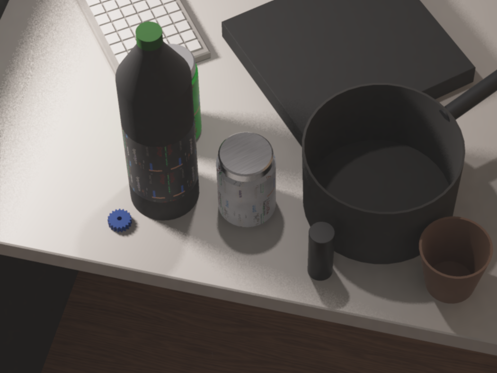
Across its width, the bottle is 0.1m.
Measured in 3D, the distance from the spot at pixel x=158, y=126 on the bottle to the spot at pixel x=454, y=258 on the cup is 0.47m.
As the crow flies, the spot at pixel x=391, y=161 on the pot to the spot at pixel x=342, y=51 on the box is 0.2m.
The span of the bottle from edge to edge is 0.1m.
